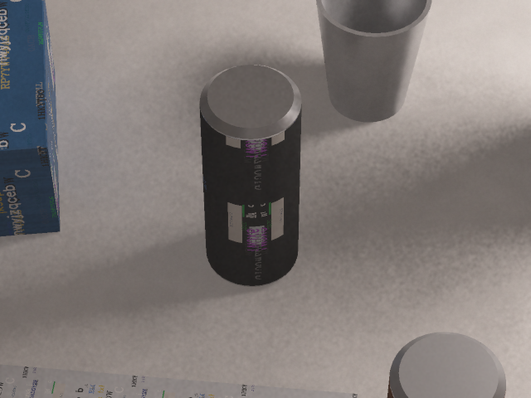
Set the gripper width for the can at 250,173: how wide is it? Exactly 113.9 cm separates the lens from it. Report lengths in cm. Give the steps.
Distance ≈ 113.9 cm (as stated)
Opposite edges: (202, 175), (299, 175)
Size in the image = 299 − 202 = 97 px
Focal length ≈ 1690 px
Real size = distance × size in the image ÷ focal length = 113.9 × 97 ÷ 1690 = 6.5 cm
